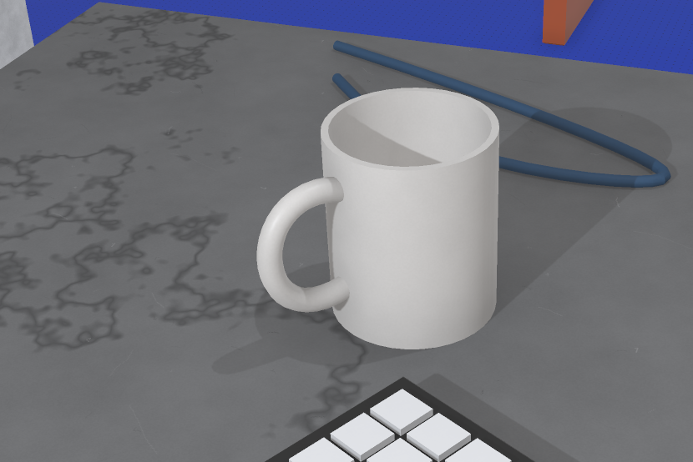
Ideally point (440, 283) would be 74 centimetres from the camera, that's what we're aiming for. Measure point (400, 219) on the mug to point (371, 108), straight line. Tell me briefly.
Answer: It's about 6.6 centimetres.
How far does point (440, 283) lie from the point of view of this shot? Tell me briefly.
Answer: Maybe 49.8 centimetres.
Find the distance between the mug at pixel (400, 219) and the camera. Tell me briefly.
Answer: Estimated at 48.1 centimetres.
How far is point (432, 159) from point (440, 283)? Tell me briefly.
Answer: Close to 6.7 centimetres.
